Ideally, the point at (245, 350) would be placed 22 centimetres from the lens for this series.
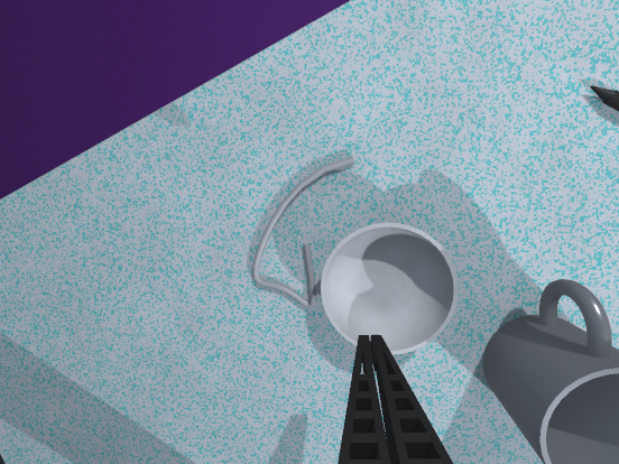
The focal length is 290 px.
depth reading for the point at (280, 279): 24.6 centimetres.
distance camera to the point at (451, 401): 22.7 centimetres.
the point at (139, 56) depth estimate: 119.7 centimetres.
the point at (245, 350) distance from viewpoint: 25.7 centimetres.
